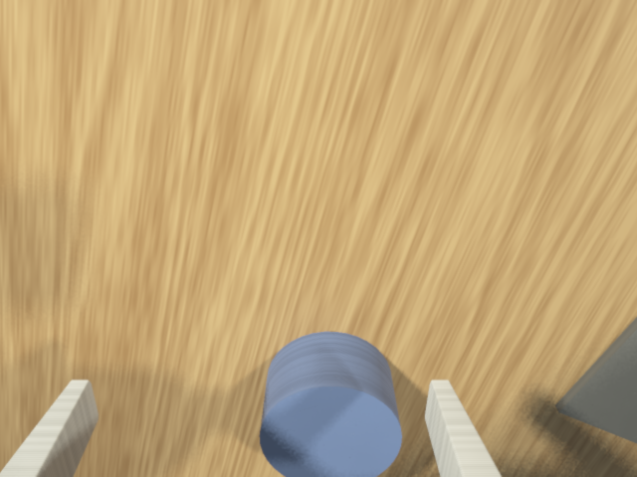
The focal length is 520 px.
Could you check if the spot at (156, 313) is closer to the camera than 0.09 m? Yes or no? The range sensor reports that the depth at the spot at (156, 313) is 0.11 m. No
